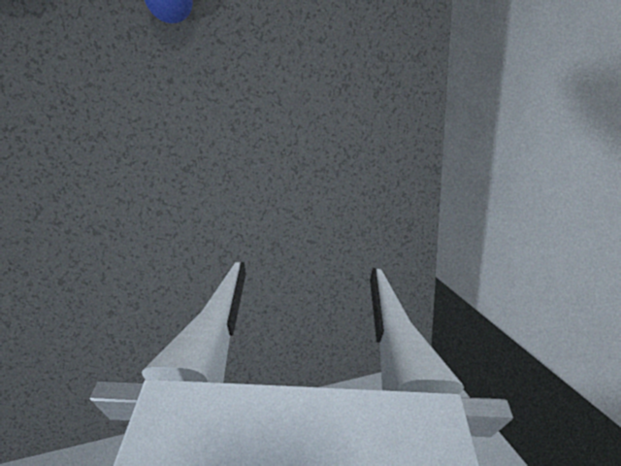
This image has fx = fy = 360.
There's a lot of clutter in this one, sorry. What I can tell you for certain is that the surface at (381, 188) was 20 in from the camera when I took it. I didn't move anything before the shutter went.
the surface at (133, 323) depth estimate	19.3 in
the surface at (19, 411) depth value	19.4 in
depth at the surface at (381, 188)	20 in
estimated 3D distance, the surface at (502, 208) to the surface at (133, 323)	26 in
